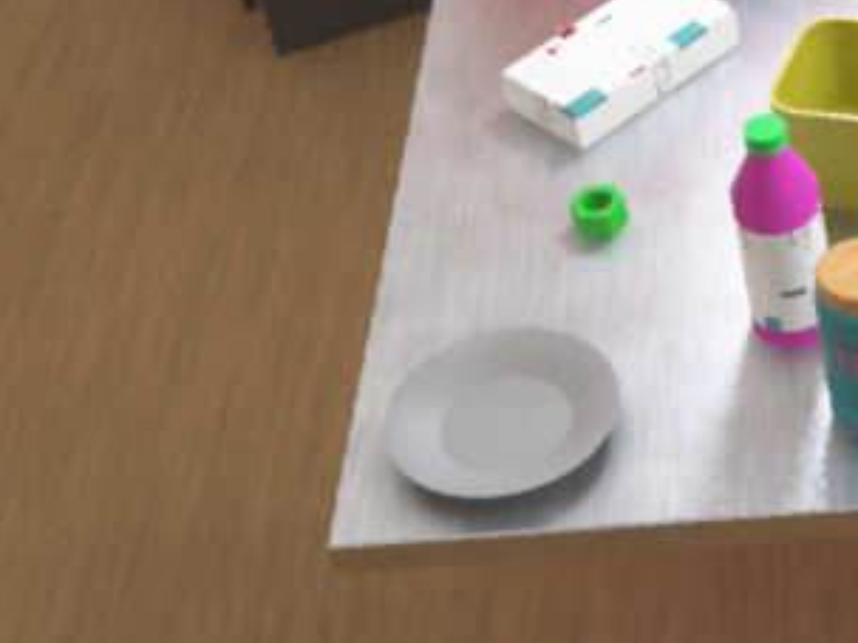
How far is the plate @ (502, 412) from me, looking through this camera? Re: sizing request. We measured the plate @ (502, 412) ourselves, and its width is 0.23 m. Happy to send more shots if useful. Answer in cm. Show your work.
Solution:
True size = 23.0 cm, as given
Endpoints: (387, 450), (616, 374)
Size in pixels = sqrt((616 - 387)^2 + (450 - 374)^2) = 241 px
Focal length ≈ 2600 px
Depth = focal length * true size / size in pixels = 2600 * 23.0 / 241 = 248.1 cm
